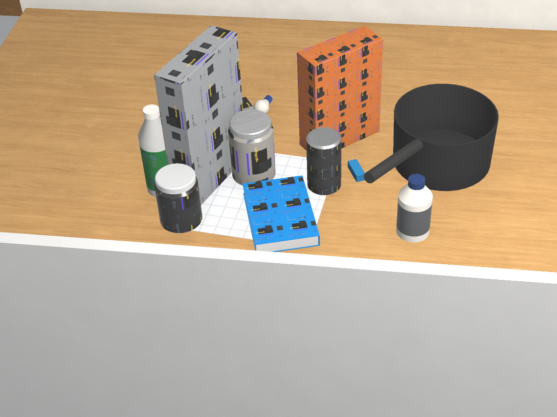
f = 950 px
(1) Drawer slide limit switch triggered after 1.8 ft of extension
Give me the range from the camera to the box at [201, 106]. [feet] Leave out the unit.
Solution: 5.7
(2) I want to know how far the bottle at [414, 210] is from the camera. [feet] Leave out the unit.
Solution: 5.5
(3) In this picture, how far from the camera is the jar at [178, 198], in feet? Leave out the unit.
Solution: 5.6
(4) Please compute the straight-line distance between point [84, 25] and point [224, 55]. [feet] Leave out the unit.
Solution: 2.4
